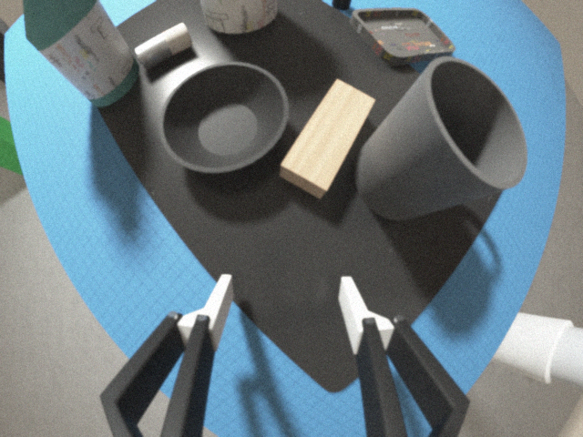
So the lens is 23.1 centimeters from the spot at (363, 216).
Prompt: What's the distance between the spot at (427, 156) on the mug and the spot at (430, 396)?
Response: 13 centimeters

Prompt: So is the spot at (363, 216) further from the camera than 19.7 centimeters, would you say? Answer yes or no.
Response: yes

